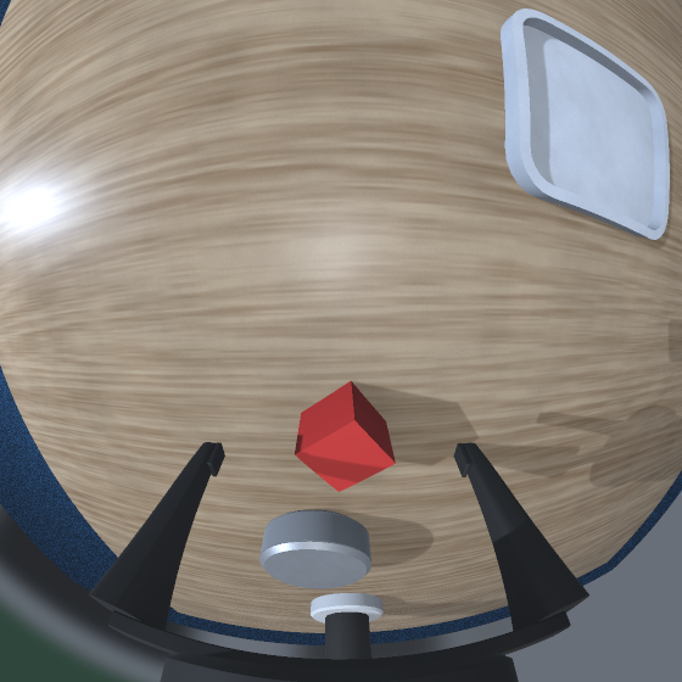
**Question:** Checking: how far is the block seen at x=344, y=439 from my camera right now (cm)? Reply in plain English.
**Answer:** 13.1cm or so.

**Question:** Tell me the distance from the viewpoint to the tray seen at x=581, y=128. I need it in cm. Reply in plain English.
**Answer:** Roughly 10.2cm from the viewpoint.

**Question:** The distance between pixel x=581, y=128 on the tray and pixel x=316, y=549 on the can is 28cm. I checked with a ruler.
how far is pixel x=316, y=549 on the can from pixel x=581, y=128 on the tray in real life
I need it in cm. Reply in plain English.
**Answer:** 28cm

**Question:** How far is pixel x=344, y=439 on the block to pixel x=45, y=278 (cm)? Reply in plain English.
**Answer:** Straight line: 19.6cm.

